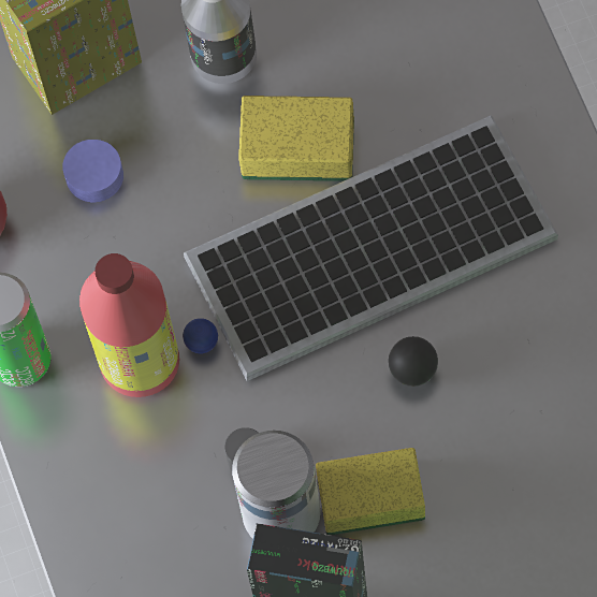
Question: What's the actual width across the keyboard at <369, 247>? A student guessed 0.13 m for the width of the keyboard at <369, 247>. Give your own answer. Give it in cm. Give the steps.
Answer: Depth ≈ 242.9 cm
Endpoints: (341, 181), (400, 310)
Apparent span = √((400 − 341)² + (310 − 181)²) = 142 px
Focal length ≈ 2780 px
Physical span = depth × apparent span ÷ focal length = 242.9 × 142 ÷ 2780 = 12.4 cm
